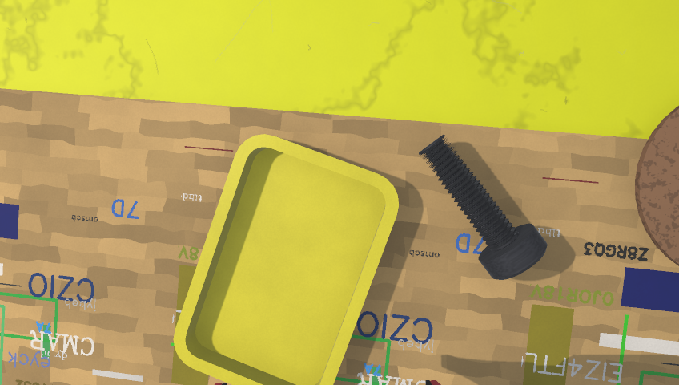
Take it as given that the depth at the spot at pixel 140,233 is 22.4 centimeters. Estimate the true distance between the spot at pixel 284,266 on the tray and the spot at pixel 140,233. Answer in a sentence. The Euclidean distance from the spot at pixel 284,266 on the tray to the spot at pixel 140,233 measures 7.5 centimeters.
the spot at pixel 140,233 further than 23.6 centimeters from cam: No
